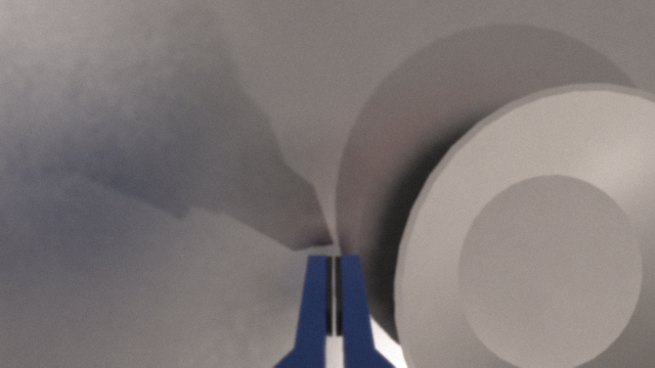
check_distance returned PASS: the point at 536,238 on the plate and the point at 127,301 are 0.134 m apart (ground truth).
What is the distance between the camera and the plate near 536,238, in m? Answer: 0.095 m.
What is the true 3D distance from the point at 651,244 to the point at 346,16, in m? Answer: 0.129 m.
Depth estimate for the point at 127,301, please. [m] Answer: 0.088 m.
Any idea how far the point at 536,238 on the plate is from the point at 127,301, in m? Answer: 0.134 m.
